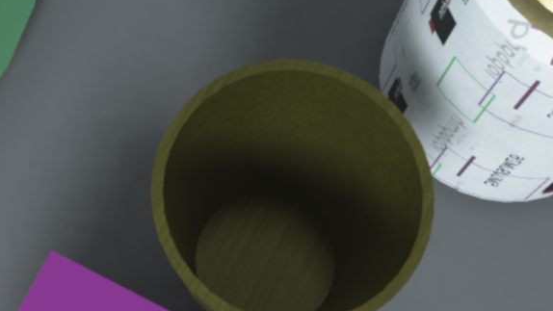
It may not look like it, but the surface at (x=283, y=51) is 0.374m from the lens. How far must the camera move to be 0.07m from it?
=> 0.304m
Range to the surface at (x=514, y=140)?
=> 0.311m
